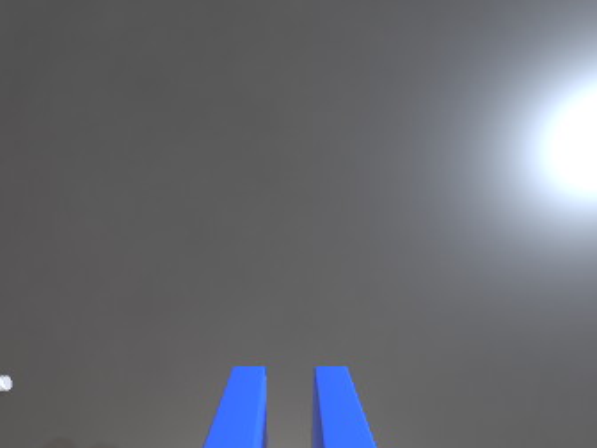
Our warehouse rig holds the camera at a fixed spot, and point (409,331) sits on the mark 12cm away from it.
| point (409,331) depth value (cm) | 12 |
